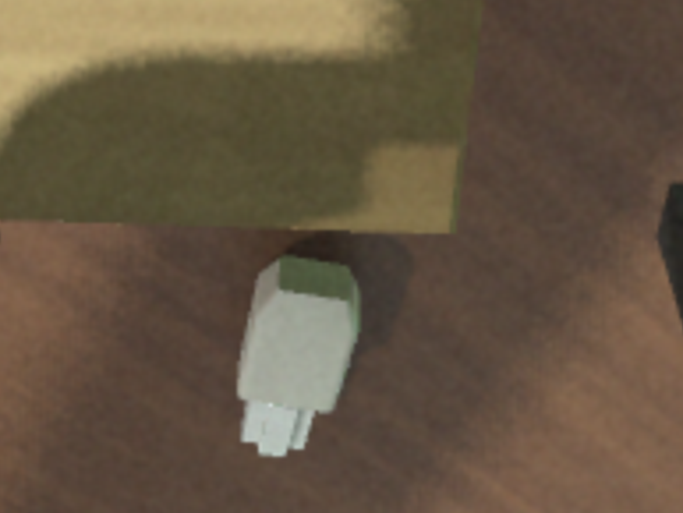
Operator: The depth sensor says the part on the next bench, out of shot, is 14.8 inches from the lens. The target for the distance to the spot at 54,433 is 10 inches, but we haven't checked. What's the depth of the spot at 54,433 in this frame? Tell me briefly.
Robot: Along the camera's viewing axis, the spot at 54,433 is 9.5 inches out.
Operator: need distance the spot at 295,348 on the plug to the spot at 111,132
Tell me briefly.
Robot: The spot at 295,348 on the plug and the spot at 111,132 are 4.3 inches apart.
